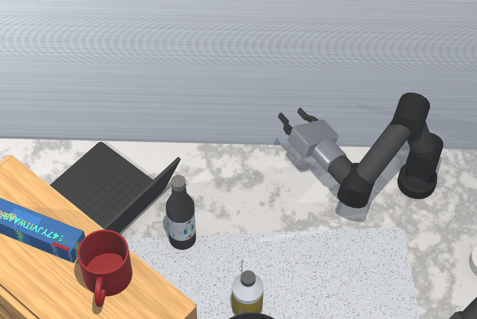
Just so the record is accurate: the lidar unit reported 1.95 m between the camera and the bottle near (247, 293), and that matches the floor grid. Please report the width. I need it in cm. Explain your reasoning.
Depth = 195.0 cm (as stated)
Opposite edges: (231, 293), (263, 293)
Apparent span = 263 - 231 = 32 px
Focal length ≈ 980 px
Real span = depth × apparent span / focal length = 195.0 × 32 / 980 = 6.4 cm
